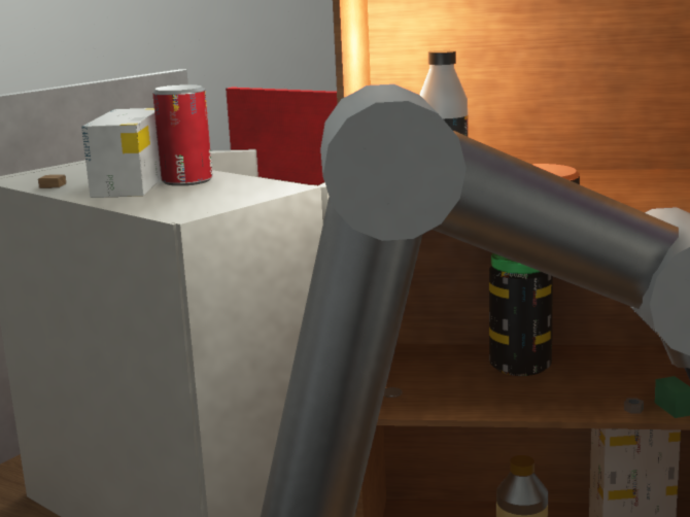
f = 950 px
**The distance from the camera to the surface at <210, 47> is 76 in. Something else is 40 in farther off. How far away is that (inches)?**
116

